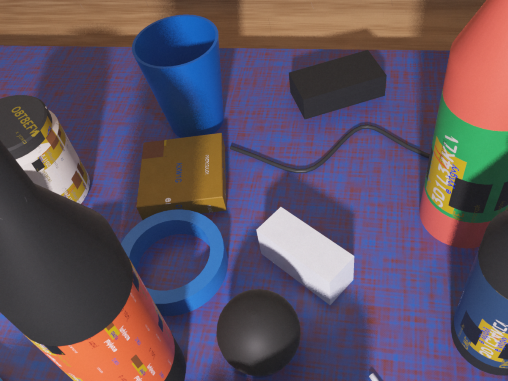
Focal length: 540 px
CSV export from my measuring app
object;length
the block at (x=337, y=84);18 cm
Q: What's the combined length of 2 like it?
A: 36 cm.
